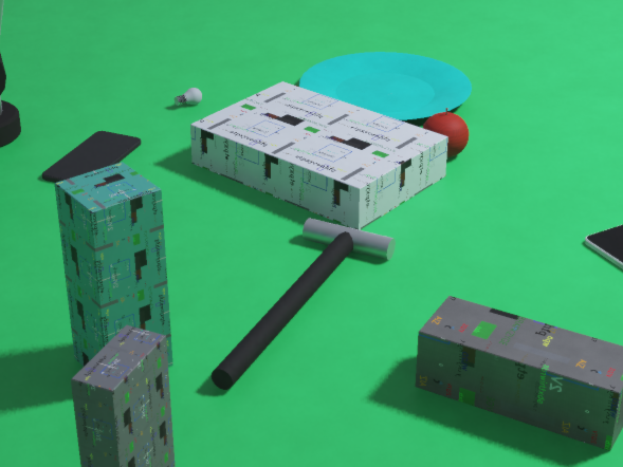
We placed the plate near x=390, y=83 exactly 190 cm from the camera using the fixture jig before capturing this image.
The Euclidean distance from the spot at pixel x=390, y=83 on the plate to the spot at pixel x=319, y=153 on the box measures 37 cm.
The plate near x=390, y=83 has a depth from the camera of 190 cm.
